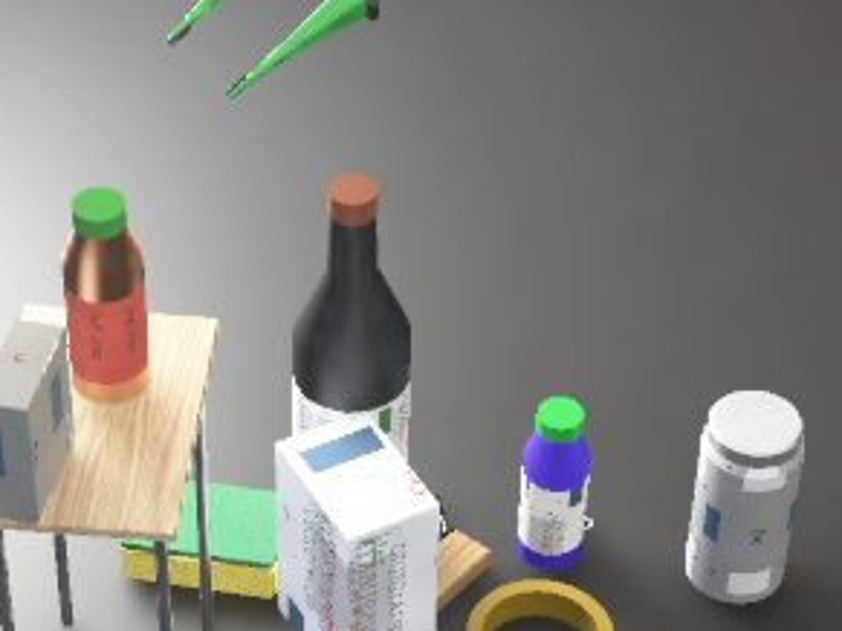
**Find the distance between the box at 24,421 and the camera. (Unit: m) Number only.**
1.47

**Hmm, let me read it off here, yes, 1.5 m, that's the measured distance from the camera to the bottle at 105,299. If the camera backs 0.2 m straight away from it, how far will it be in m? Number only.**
1.7

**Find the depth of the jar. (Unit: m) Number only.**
1.73

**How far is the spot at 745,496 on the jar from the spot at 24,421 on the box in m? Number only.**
0.51

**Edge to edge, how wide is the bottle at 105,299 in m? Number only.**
0.04

